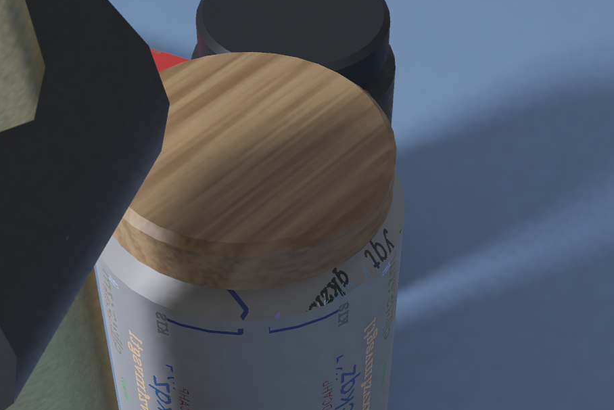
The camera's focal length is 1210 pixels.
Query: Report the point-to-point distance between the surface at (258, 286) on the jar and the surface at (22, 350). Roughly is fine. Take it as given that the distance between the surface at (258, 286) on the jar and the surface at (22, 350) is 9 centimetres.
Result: 9 centimetres
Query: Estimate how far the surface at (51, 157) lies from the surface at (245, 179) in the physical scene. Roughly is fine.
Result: 9 centimetres
